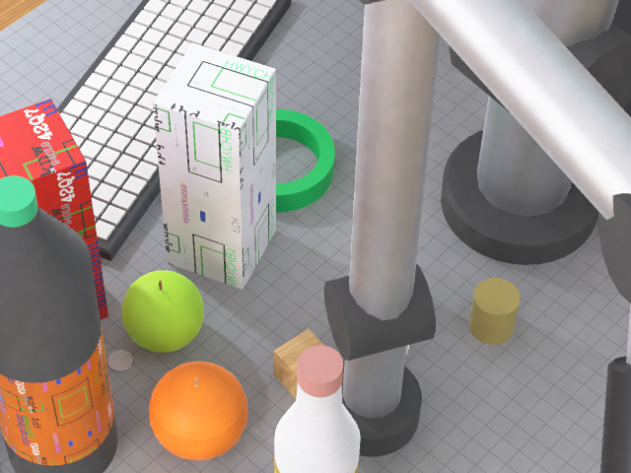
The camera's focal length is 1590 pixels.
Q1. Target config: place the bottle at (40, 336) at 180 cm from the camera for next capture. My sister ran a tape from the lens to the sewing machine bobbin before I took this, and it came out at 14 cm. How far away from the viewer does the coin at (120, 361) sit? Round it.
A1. 131 cm

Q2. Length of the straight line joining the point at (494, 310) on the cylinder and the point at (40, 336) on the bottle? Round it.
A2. 40 cm

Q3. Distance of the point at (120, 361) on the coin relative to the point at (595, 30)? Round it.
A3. 47 cm

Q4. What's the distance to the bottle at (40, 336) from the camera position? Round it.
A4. 107 cm

